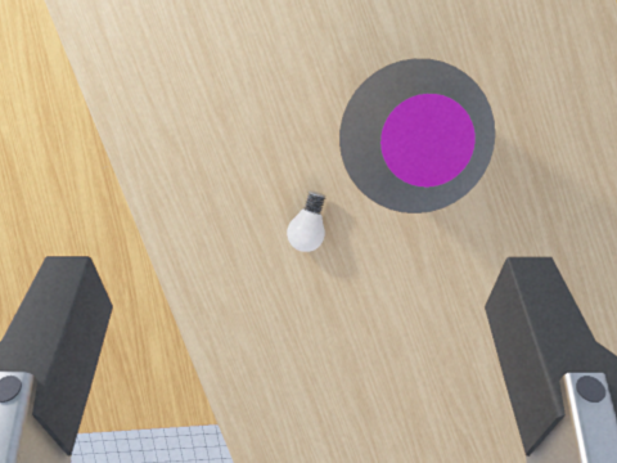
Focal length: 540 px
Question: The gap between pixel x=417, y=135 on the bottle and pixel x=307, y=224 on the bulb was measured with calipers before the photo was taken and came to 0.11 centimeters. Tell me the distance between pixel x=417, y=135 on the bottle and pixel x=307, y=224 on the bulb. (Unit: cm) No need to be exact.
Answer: Roughly 21 centimeters. The 0.11 centimeters figure must have the wrong number or unit.

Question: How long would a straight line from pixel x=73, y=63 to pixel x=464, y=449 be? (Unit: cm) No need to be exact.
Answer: around 42 centimeters

